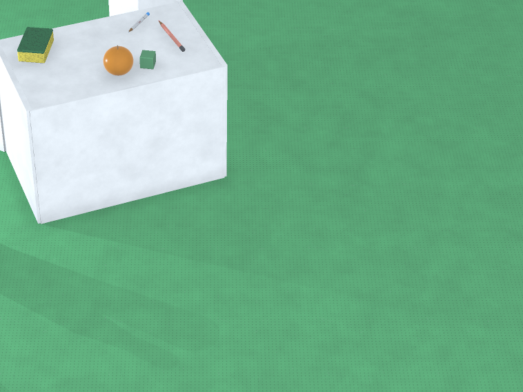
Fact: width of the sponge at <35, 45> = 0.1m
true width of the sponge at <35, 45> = 0.1m
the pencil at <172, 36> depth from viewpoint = 4.45m
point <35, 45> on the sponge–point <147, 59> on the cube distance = 0.36m
